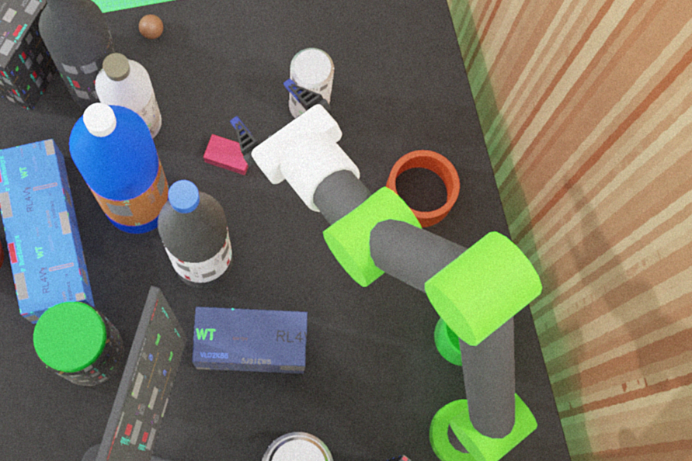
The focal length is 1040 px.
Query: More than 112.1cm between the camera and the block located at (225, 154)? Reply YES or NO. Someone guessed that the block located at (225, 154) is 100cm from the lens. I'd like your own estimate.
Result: YES
